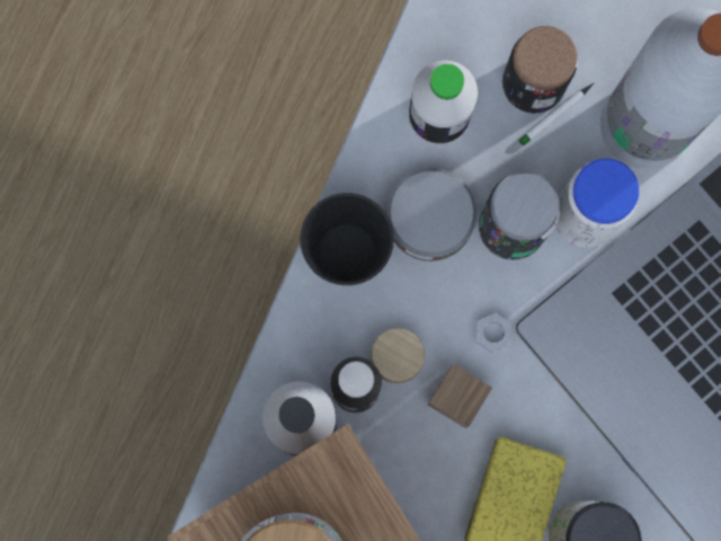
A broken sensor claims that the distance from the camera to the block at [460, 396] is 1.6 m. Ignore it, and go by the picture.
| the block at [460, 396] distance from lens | 1.43 m |
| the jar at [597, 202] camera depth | 1.36 m |
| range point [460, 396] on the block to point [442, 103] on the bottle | 0.27 m |
